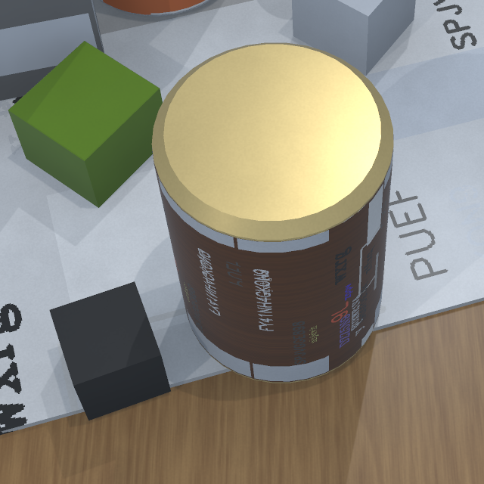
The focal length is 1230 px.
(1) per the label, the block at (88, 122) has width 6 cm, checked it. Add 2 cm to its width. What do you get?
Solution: 8 cm
